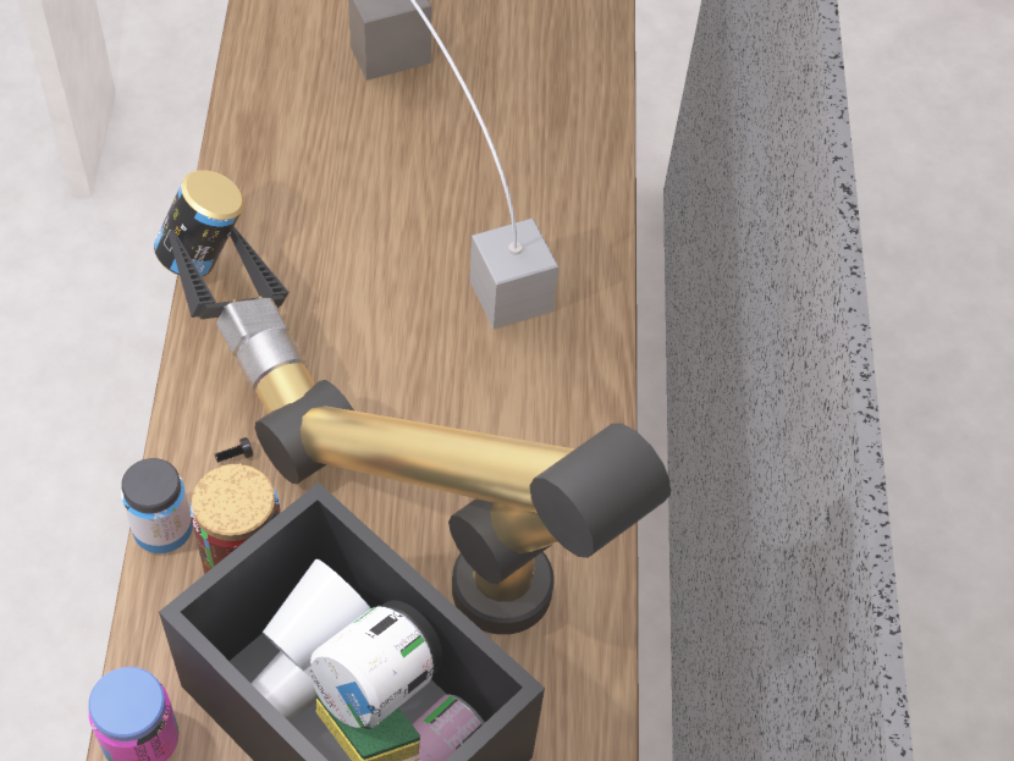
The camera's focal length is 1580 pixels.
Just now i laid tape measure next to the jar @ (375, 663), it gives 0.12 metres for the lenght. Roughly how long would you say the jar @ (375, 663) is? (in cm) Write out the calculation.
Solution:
Actual size = 12.0 cm (from the question)
No estimate is needed, so the answer is 12.0 cm.
